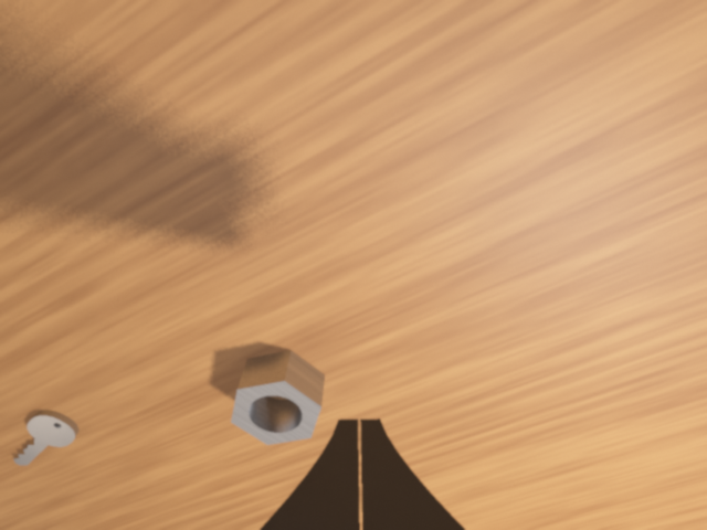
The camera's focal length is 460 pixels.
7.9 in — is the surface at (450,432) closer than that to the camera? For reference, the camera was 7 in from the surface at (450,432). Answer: Yes.
